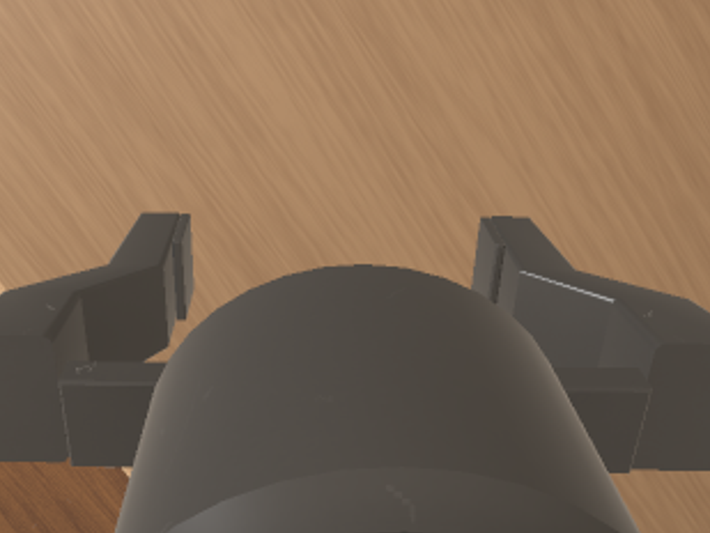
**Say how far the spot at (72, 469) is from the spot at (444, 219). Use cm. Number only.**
105

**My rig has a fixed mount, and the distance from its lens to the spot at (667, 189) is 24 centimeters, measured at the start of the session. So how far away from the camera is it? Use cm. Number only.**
24

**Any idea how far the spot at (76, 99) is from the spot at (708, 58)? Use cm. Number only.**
20

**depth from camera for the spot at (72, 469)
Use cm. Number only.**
113

